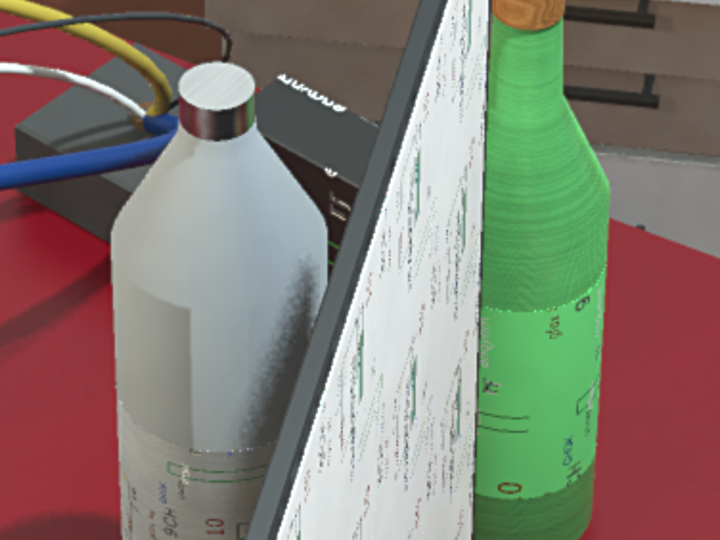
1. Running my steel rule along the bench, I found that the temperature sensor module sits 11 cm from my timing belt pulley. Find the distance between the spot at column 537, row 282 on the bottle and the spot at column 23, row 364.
Somewhere around 31 cm.
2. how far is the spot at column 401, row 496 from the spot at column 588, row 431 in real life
Around 37 cm, point to point.
